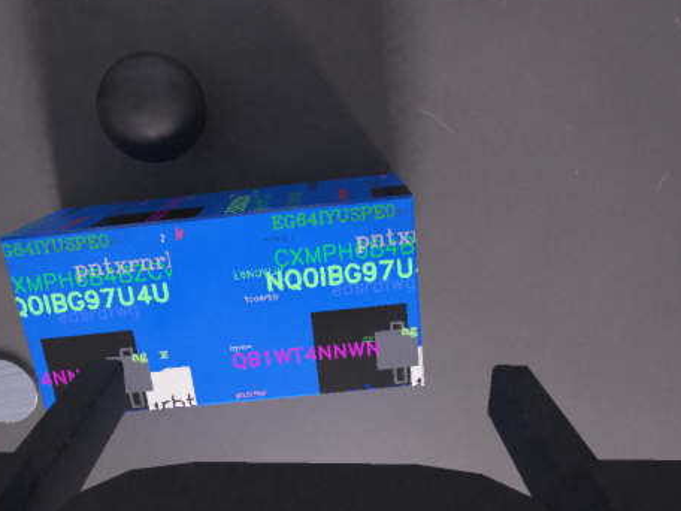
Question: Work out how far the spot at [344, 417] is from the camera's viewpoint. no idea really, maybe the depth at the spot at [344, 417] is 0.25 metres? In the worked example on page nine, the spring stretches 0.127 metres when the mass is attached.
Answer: about 0.212 metres

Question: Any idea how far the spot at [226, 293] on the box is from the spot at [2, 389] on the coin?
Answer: about 0.103 metres

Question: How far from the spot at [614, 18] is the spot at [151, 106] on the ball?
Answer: about 0.131 metres

